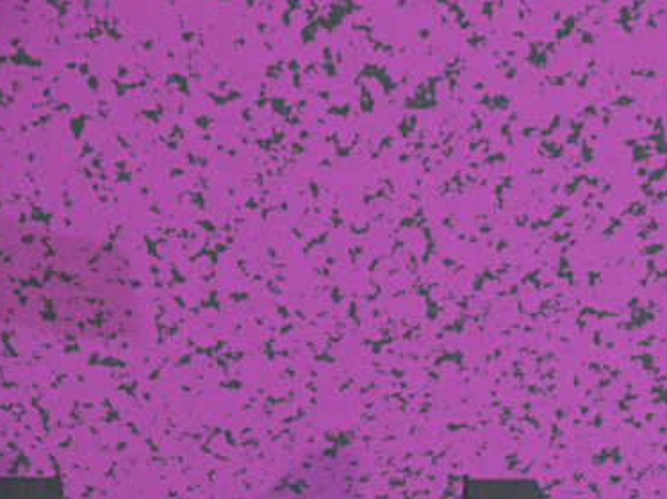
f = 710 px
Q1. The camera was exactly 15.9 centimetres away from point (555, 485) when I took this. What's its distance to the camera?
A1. 15.9 centimetres

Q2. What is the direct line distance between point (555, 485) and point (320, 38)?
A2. 10.9 centimetres

